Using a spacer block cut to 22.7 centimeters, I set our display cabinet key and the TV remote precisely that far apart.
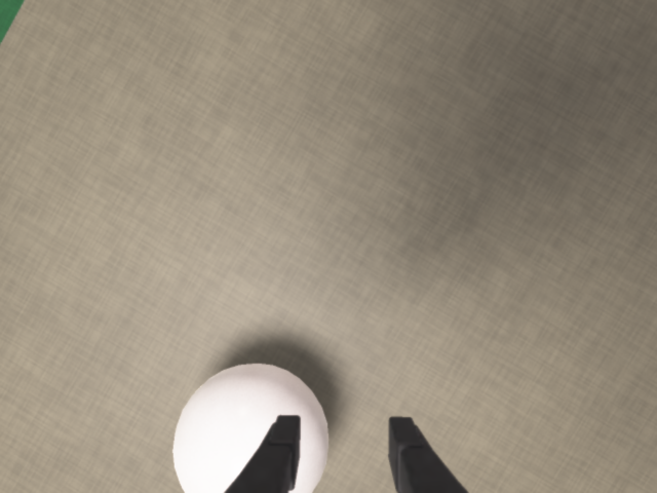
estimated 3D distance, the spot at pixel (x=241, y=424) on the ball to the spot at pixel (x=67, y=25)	21.2 centimeters
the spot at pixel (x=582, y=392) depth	25.1 centimeters
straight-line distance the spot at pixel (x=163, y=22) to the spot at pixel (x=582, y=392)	27.8 centimeters
